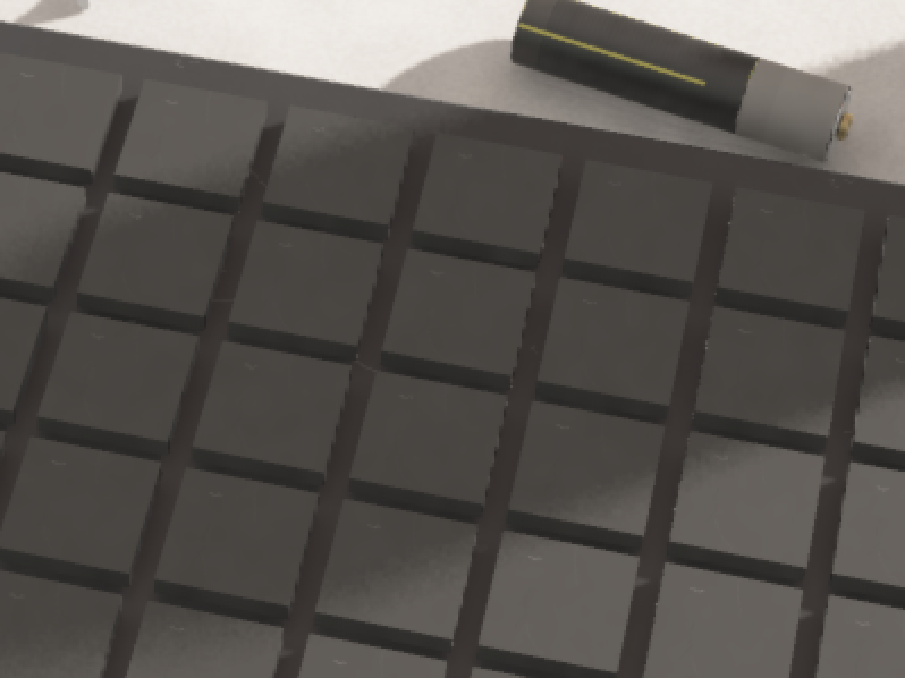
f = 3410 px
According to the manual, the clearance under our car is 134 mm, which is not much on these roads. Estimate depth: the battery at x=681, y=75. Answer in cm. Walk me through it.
True span: about 4.6 cm
Opposite edges: (517, 22), (850, 128)
Span in pixels = sqrt((850 - 517)^2 + (128 - 22)^2) = 349 px
Distance from the camera = focal length * true span / span in pixels = 3410 * 4.6 / 349 = 44.9 cm
